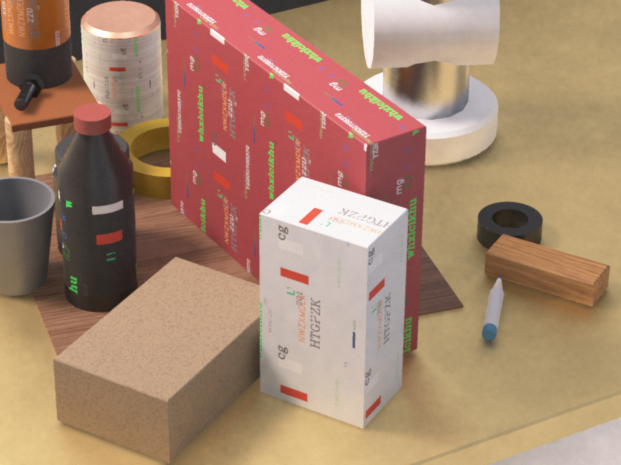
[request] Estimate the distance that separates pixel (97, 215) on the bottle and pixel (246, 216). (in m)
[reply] about 0.14 meters
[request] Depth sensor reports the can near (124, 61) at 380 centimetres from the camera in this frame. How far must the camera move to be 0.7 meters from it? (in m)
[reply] 3.1 meters
